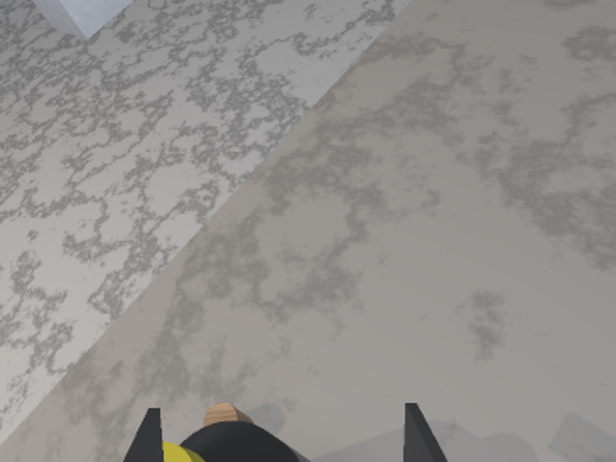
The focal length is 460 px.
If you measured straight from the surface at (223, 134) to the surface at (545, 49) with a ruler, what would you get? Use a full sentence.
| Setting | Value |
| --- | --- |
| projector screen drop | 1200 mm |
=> The 3D distance between the surface at (223, 134) and the surface at (545, 49) comes to 1299 mm.
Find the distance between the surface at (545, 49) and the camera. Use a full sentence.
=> Relative to the camera, the surface at (545, 49) sits at a depth of 482 mm.
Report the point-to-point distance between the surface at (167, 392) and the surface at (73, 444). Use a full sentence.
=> The segment joining the surface at (167, 392) and the surface at (73, 444) has a length of 88 mm.
